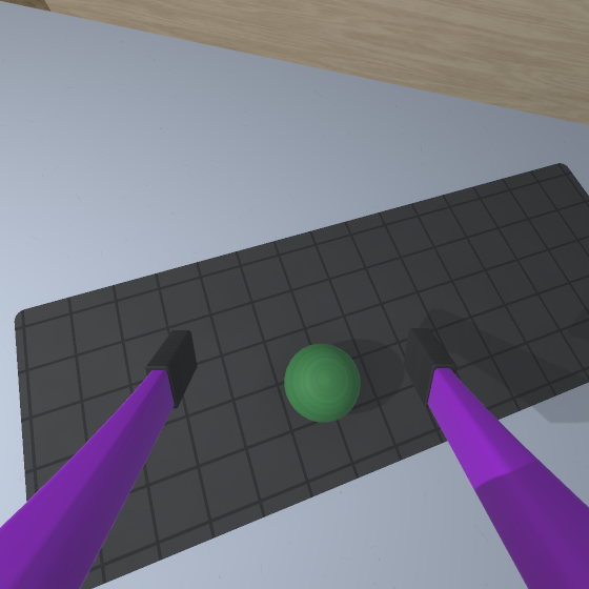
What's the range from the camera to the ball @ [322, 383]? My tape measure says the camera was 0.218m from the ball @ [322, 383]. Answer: No need to estimate: it's 0.218m.
